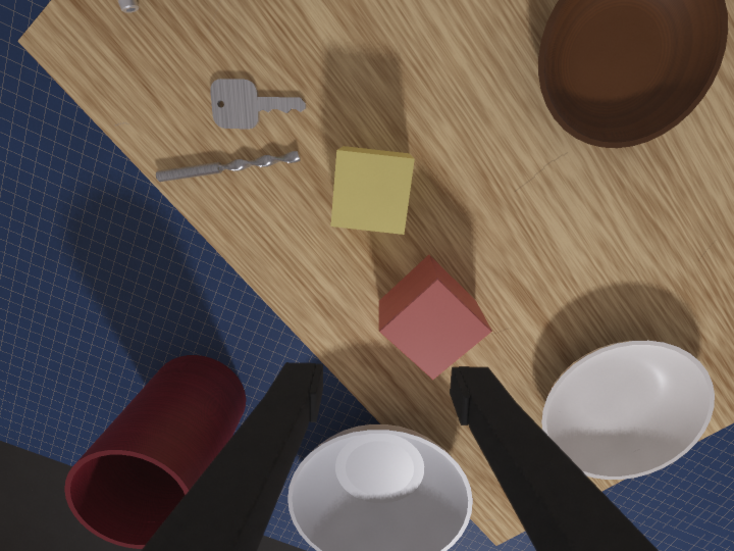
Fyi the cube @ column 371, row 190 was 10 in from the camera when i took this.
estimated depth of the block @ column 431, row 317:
10.8 in
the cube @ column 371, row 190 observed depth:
10 in
